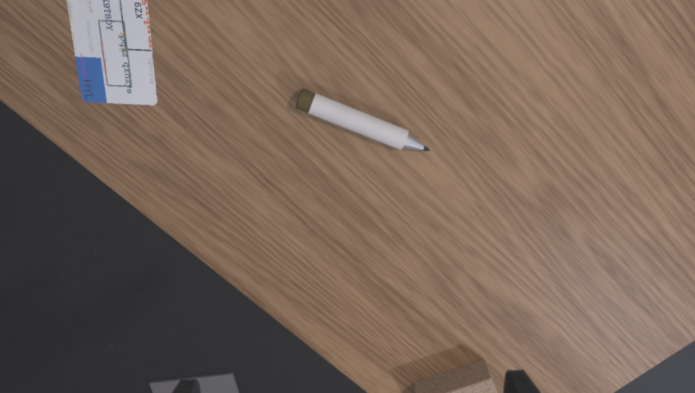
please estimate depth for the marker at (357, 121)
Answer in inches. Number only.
13.5
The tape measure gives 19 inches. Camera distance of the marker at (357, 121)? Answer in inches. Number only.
19
